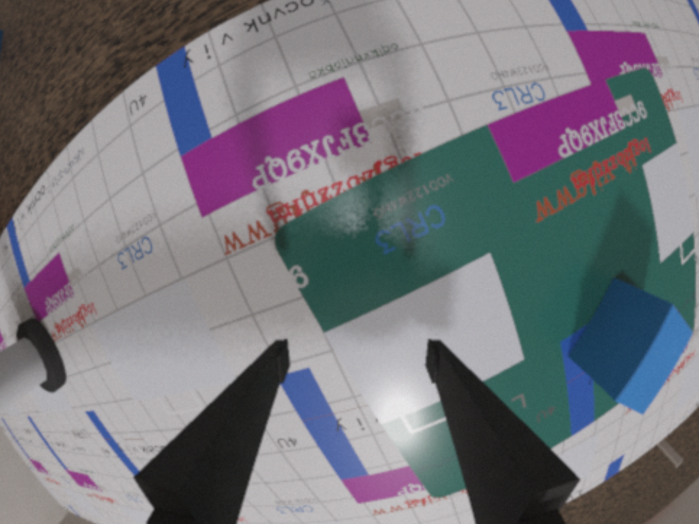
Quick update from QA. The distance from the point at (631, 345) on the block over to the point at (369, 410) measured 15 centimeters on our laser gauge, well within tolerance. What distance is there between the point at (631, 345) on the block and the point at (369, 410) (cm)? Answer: 15
